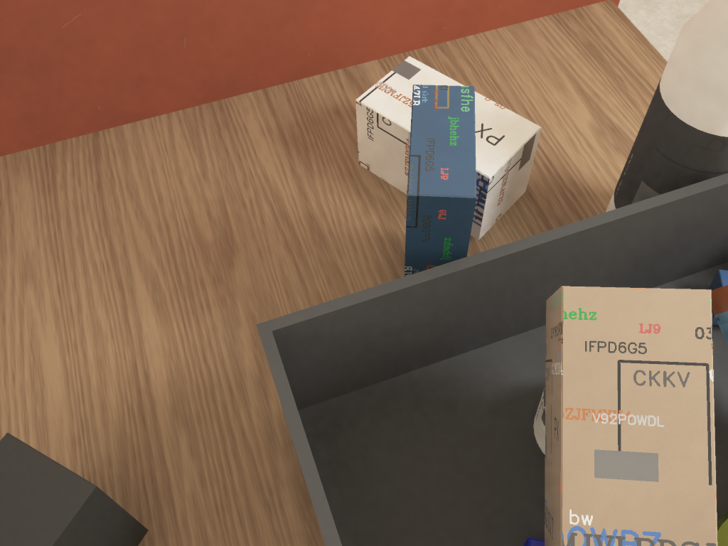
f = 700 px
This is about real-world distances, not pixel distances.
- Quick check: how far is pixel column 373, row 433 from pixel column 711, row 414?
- The distance is about 0.221 metres.
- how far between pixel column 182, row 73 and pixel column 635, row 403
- Looks like 0.486 metres.
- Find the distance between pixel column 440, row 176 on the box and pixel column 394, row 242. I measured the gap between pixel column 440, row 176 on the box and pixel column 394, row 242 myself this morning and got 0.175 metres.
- Straight line: 0.175 metres.
